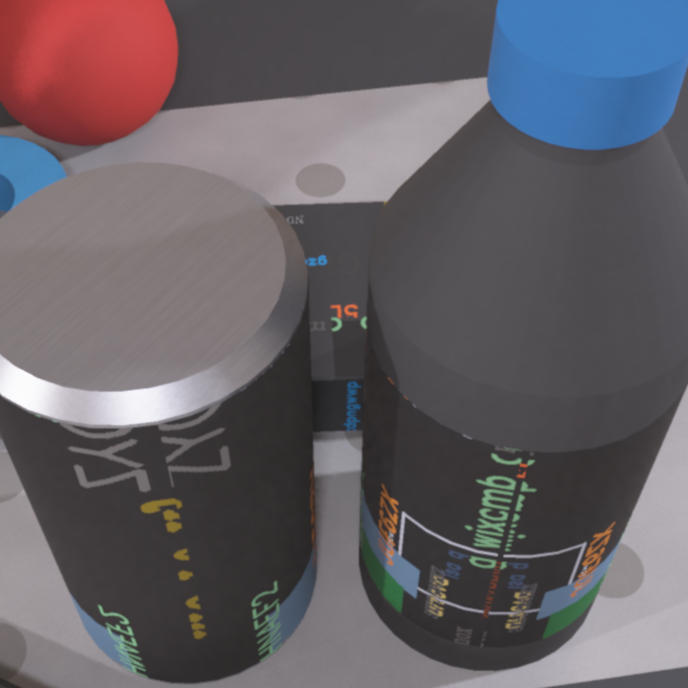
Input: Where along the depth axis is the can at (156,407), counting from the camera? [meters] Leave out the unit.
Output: 0.182
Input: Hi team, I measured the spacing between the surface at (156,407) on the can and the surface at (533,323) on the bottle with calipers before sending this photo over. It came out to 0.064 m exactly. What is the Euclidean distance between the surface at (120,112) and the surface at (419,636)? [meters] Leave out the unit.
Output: 0.208
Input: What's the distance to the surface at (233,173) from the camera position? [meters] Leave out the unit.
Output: 0.392
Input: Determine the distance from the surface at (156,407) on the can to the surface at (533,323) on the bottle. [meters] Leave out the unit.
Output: 0.064
